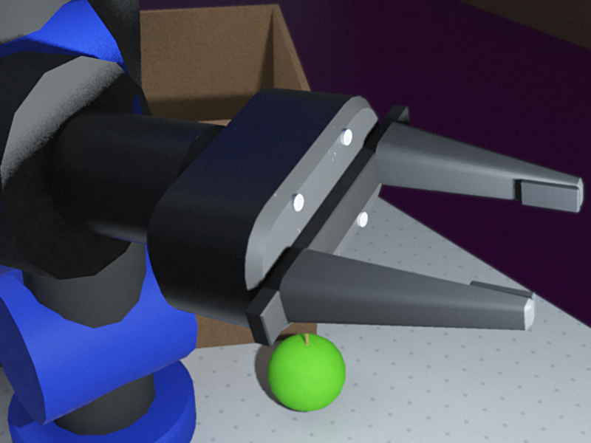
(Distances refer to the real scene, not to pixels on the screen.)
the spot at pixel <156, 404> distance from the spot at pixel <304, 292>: 46cm
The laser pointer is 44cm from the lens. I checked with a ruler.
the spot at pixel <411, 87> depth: 352cm
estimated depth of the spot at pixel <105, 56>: 34cm
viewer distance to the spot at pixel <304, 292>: 24cm
